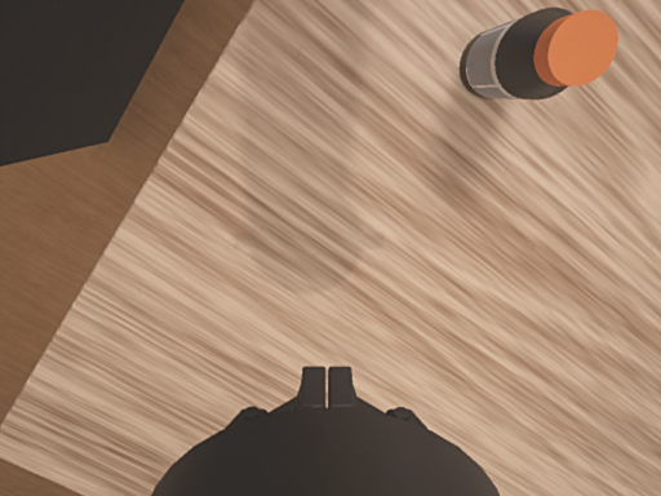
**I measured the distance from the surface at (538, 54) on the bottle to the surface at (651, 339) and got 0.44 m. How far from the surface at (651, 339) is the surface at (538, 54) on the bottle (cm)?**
44 cm.

